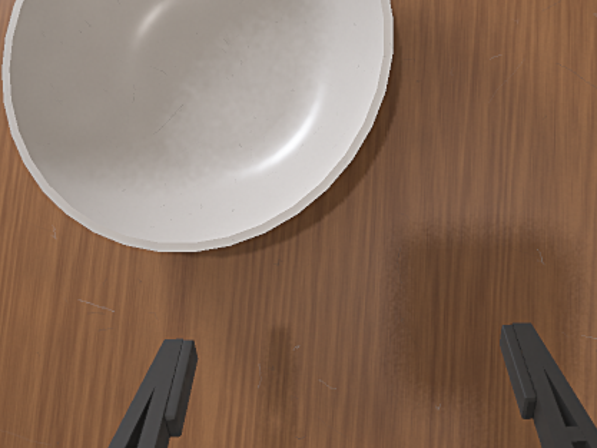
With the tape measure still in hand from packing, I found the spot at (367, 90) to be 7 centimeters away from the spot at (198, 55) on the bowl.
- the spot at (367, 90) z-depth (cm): 19
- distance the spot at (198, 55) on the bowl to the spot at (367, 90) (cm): 7
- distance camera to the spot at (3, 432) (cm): 24
